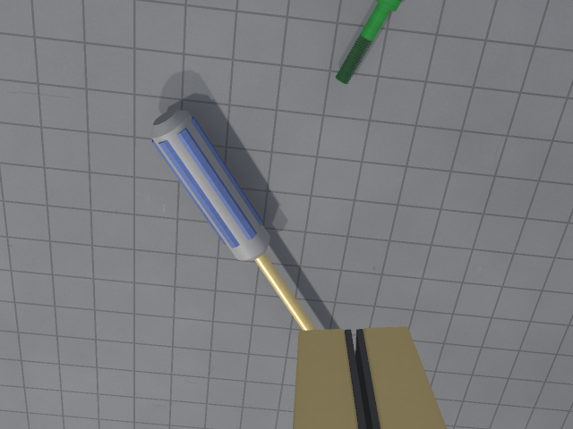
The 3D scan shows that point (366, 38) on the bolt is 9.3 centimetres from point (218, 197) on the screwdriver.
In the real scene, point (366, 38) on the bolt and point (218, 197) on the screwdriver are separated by 9.3 centimetres, point to point.
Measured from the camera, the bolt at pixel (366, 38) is 29 centimetres away.
